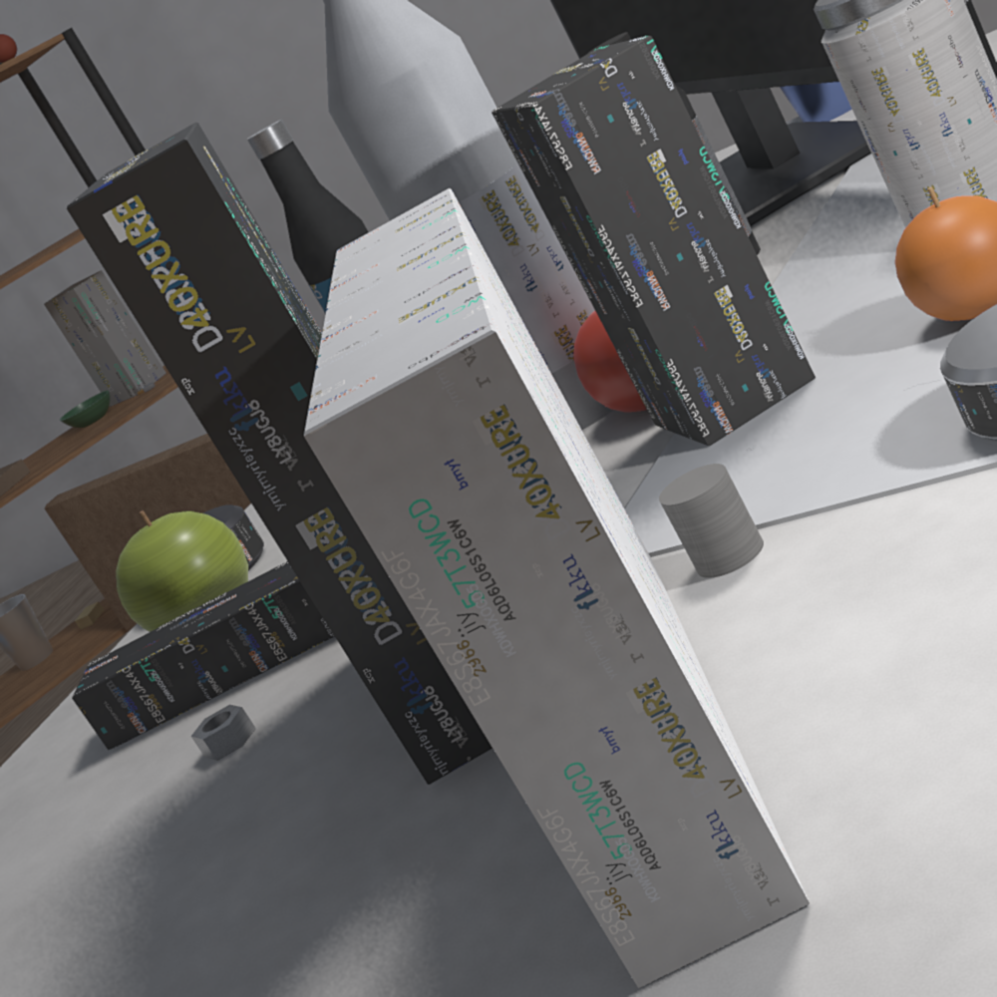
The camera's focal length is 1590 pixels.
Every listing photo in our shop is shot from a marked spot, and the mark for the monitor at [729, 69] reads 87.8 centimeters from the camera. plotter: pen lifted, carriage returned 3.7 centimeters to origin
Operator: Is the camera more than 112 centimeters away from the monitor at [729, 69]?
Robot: No
